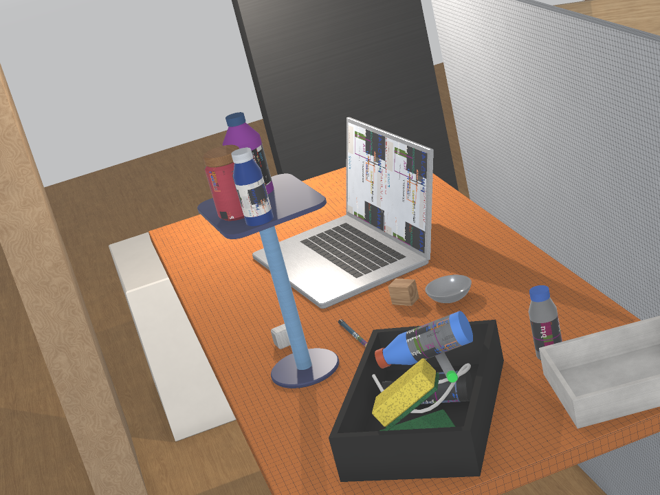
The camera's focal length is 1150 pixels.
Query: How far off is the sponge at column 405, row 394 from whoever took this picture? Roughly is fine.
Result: approximately 1.6 metres
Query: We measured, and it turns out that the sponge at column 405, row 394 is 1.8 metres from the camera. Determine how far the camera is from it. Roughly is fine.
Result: 1.8 metres
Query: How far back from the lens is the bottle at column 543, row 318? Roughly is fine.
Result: approximately 2 metres
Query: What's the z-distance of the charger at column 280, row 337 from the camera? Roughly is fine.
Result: approximately 2.3 metres
